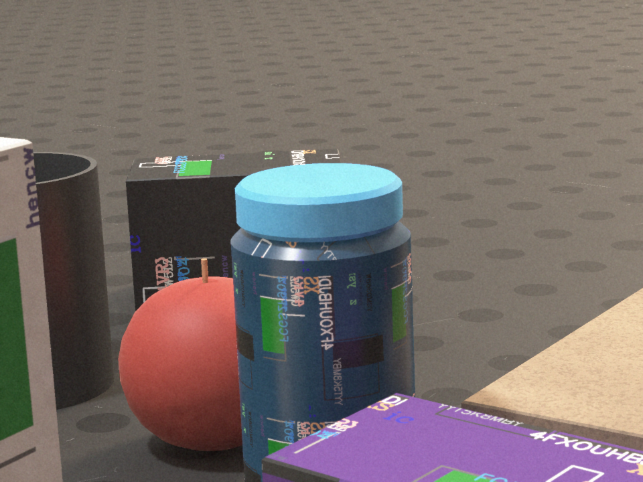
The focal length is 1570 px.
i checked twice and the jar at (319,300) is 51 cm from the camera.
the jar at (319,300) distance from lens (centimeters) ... 51
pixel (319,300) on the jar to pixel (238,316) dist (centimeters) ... 3.6
